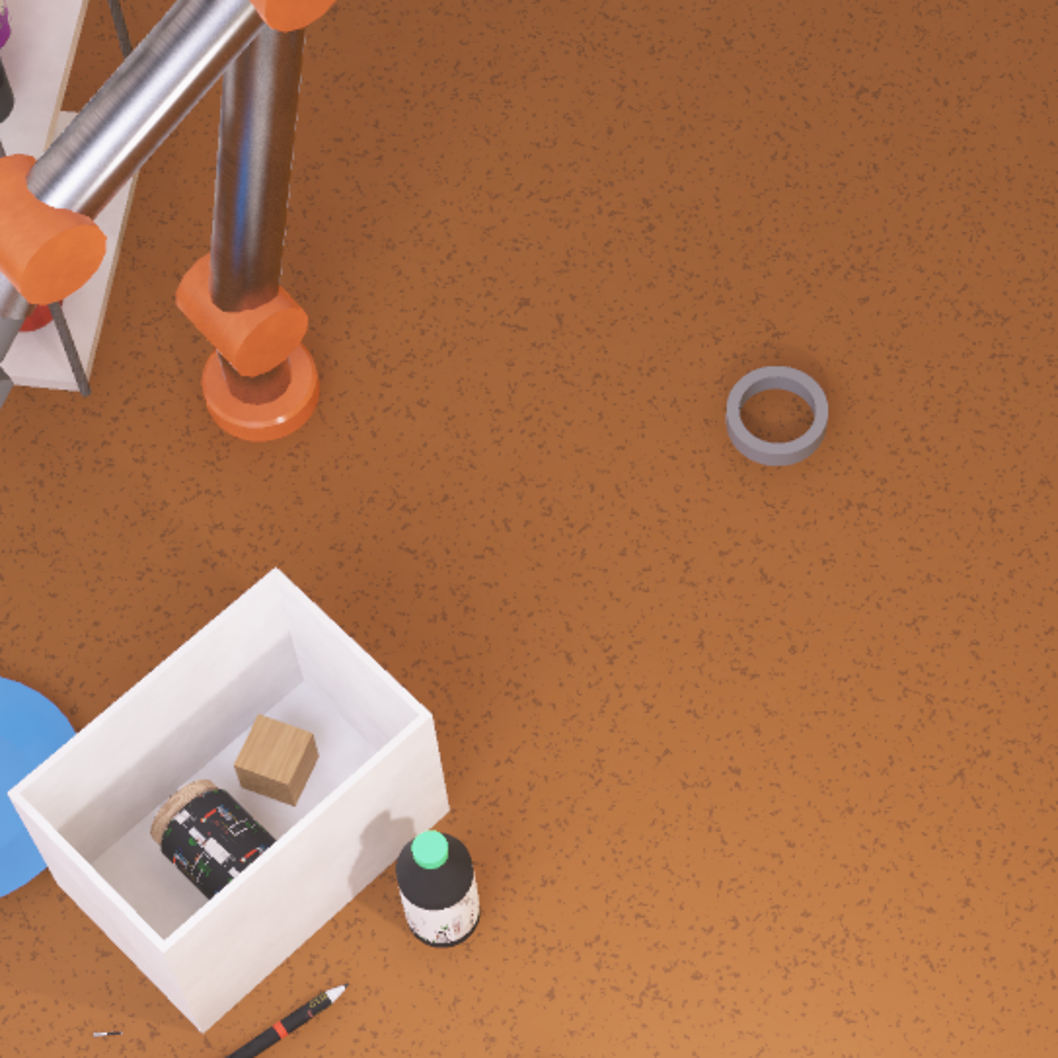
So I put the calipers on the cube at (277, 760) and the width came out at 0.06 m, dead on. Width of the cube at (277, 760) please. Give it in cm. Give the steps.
Physical size ≈ 6.0 cm, as given
Answer: 6.0 cm
